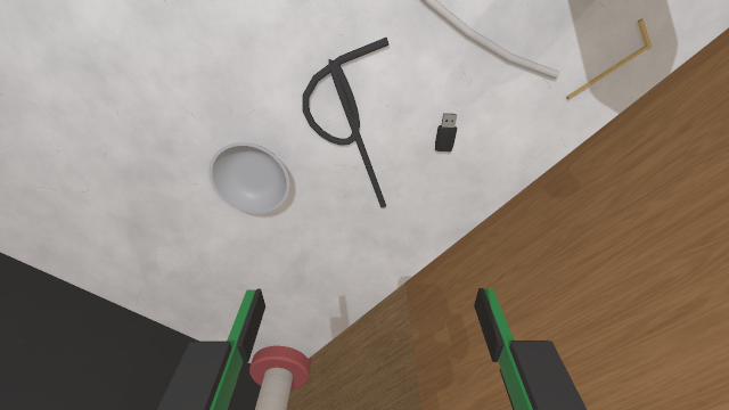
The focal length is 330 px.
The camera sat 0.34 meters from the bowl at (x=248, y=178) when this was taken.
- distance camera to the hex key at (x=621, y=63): 0.28 meters
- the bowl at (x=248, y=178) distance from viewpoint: 0.34 meters
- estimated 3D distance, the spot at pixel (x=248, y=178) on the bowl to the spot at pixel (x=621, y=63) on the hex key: 0.35 meters
